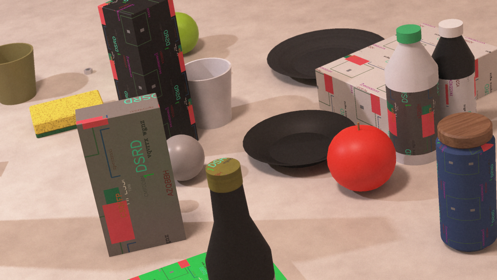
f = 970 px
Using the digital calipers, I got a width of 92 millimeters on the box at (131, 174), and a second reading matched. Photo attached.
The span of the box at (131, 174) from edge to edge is 92 millimeters.
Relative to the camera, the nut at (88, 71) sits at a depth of 1630 millimeters.
